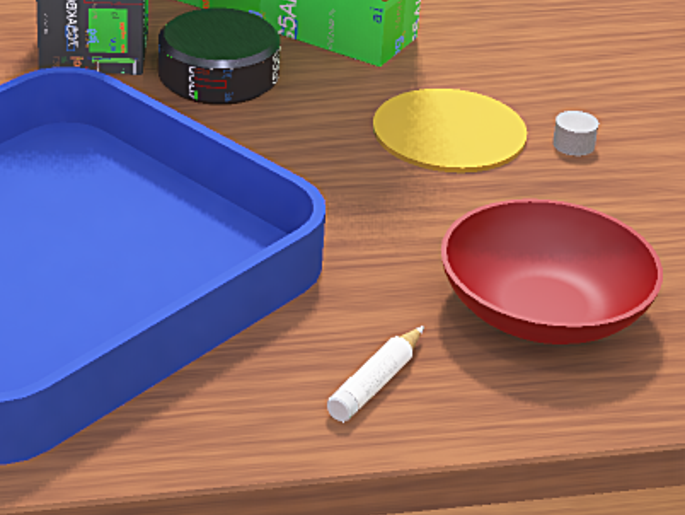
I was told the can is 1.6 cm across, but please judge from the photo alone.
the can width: 8.2 cm
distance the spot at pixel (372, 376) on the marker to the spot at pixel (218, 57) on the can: 31.9 cm
